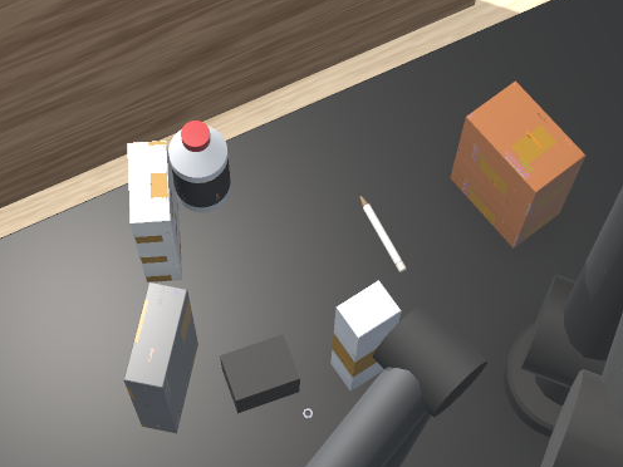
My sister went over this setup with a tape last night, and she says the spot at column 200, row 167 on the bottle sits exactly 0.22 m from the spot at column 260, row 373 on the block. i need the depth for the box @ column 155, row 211 1.35 m
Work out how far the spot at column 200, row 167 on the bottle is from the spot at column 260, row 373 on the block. 0.22 m
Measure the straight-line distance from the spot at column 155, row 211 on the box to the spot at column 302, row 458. 0.3 m
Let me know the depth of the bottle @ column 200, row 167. 1.44 m
